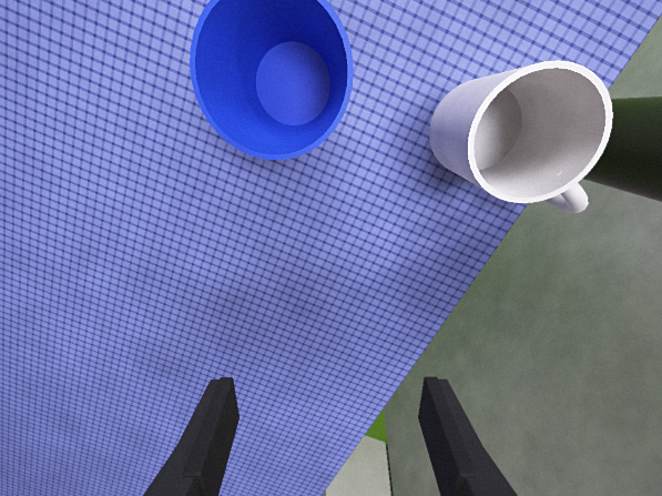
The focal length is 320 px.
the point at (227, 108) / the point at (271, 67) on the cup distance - 6.2 centimeters.
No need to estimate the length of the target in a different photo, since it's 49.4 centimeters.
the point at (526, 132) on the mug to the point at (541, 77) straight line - 6.2 centimeters.
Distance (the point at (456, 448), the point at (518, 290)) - 68.6 centimeters.
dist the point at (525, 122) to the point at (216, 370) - 37.6 centimeters.
